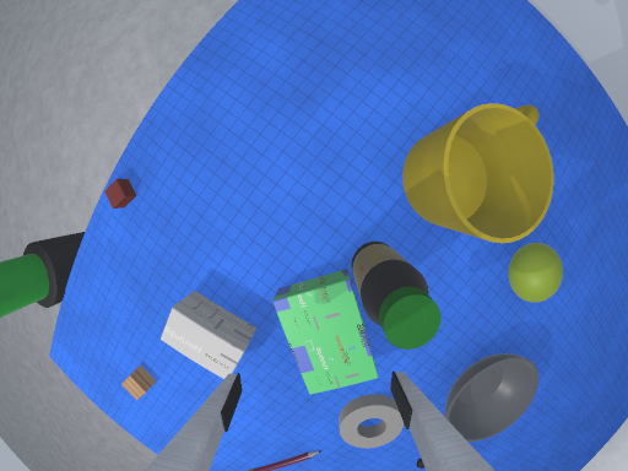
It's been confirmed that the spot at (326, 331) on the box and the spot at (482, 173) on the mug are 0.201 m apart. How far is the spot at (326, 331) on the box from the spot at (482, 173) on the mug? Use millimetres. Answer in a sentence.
The Euclidean distance from the spot at (326, 331) on the box to the spot at (482, 173) on the mug measures 201 millimetres.
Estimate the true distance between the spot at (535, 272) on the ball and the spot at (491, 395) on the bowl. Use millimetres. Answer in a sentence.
A straight line from the spot at (535, 272) on the ball to the spot at (491, 395) on the bowl would be 173 millimetres long.
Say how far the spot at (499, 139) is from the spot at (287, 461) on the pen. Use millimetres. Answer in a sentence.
Between the spot at (287, 461) on the pen and the spot at (499, 139), the distance is 414 millimetres.
